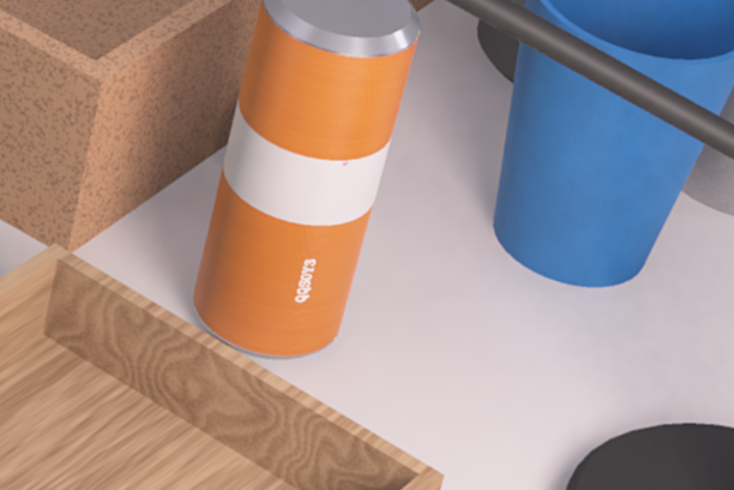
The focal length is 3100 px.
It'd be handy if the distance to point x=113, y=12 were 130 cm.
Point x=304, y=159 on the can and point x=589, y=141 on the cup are 13 cm apart.
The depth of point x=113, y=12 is 123 cm.
